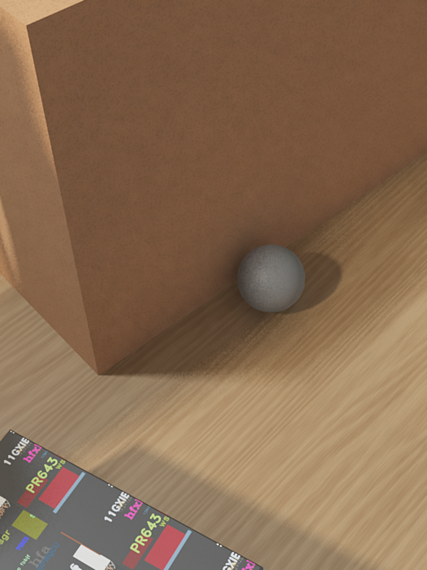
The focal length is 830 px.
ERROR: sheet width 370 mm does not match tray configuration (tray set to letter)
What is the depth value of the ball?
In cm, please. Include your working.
Real size ≈ 3.9 cm
Edges: (237, 278), (304, 278)
Size in the image = 304 − 237 = 67 px
Depth = focal length × real size / size in the image = 830 × 3.9 / 67 = 48.3 cm
